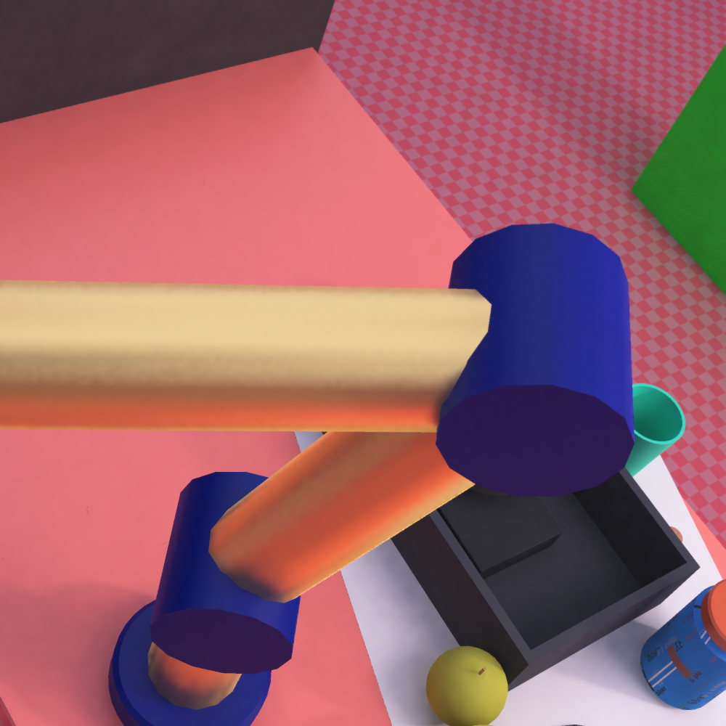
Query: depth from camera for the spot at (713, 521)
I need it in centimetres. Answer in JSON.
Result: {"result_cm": 212.6}
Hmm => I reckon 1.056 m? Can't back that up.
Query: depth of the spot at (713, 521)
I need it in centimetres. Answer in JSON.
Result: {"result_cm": 212.6}
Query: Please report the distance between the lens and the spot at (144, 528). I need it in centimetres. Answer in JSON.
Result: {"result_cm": 102.6}
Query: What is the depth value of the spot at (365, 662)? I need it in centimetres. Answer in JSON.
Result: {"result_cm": 101.2}
